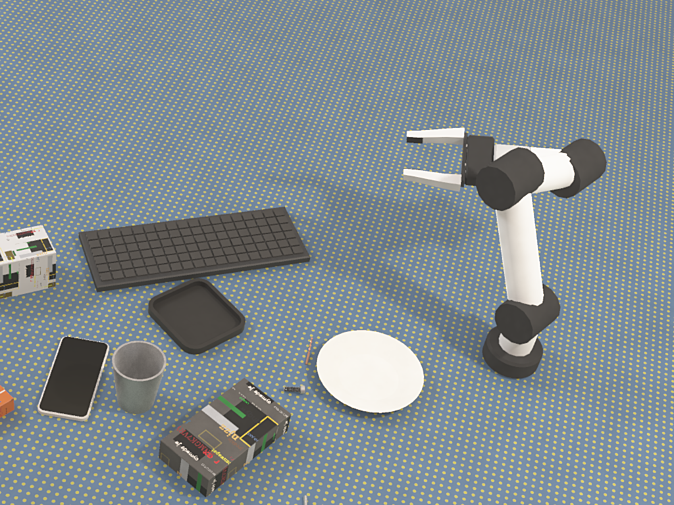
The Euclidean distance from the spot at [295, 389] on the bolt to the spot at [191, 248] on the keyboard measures 0.32 m.
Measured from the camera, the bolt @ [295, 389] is 1.82 m away.
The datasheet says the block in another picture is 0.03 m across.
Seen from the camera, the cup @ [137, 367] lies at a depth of 1.76 m.
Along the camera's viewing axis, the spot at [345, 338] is 1.9 m out.
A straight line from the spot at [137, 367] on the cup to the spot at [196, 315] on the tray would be 0.17 m long.
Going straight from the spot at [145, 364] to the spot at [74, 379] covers 0.11 m.
